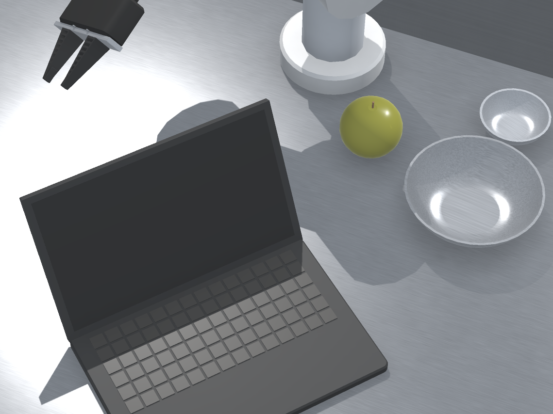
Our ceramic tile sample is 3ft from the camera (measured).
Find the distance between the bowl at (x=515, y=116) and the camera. ~6ft
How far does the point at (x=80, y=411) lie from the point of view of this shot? ~5ft
